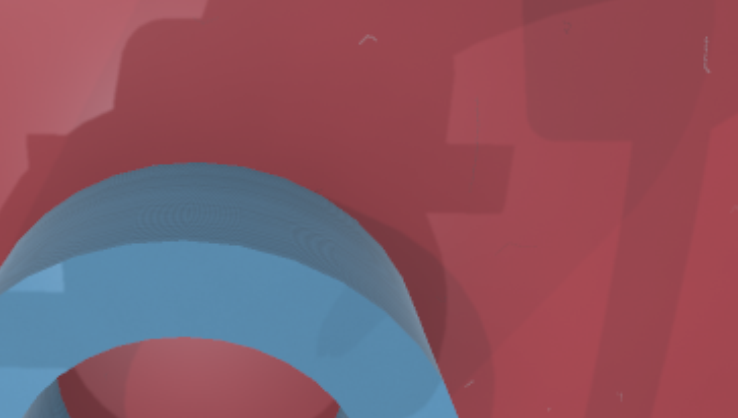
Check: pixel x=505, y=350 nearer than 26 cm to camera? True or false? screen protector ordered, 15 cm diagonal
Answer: true
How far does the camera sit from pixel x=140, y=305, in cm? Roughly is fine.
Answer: 15
